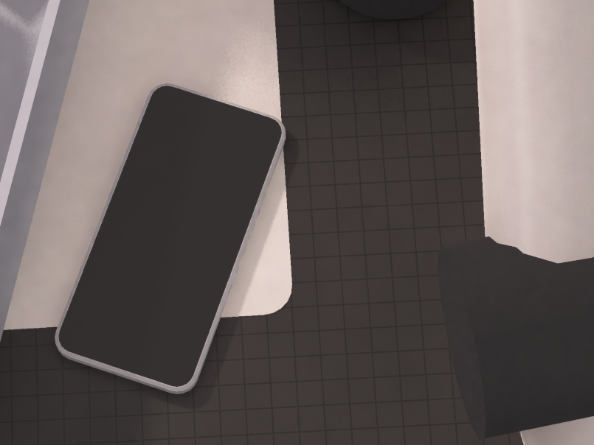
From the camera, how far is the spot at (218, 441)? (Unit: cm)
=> 112.1 centimeters.
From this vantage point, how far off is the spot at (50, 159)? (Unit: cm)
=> 116.8 centimeters.
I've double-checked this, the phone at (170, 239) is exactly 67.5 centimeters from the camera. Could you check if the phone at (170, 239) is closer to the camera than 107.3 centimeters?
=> Yes.
